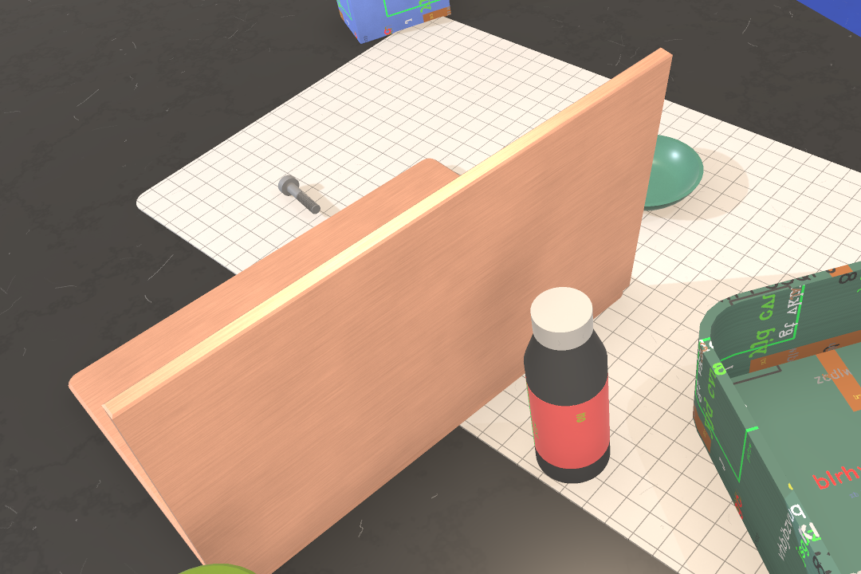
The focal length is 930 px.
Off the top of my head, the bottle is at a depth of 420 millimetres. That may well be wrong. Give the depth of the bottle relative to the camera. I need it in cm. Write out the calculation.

True size ≈ 4.1 cm
Endpoints: (527, 387), (608, 383)
Size in the image = sqrt((608 - 527)^2 + (387 - 383)^2) = 81 px
Depth = focal length * true size / size in the image = 930 * 4.1 / 81 = 47.1 cm
